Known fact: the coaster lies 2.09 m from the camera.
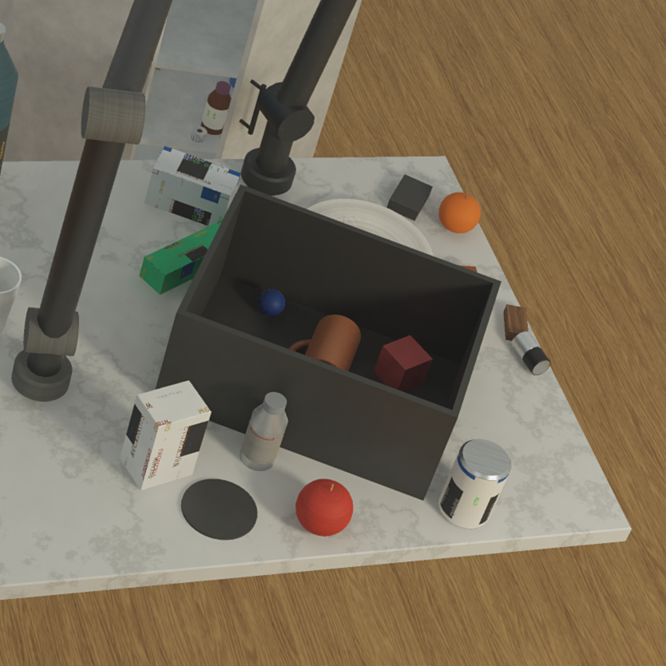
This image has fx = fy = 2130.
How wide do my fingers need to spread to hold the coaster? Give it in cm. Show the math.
Depth ≈ 209.0 cm, as given
Edge pixels: (183, 497), (256, 521)
Apparent size = √((256 - 183)² + (521 - 497)²) = 77 px
Real size = depth · apparent size / focal length = 209.0 · 77 / 2130 = 7.6 cm
